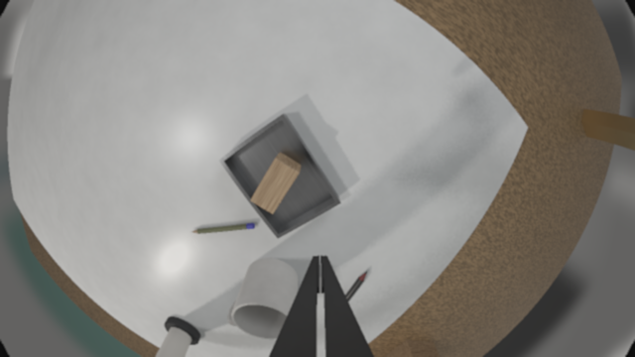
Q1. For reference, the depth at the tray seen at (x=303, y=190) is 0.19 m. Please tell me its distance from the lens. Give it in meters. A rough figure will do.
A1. 0.19 m

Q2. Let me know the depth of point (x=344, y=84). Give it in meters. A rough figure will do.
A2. 0.17 m

